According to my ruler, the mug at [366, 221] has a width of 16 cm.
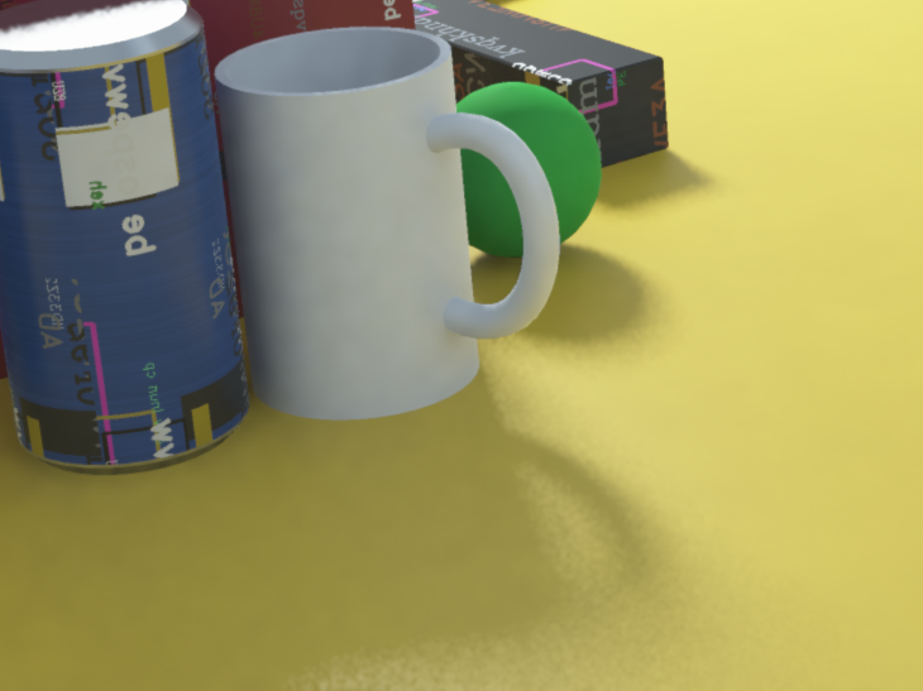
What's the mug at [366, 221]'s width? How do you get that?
Real size = 16.0 cm (from the question)
Answer: 16.0 cm
